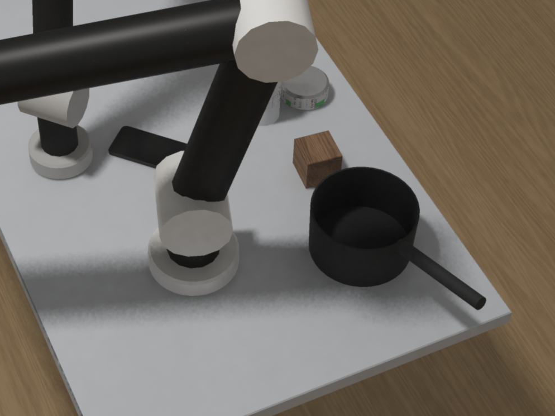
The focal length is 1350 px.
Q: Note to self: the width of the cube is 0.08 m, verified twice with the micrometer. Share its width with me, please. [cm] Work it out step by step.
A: Physical size ≈ 8.0 cm (given)
Answer: 8.0 cm
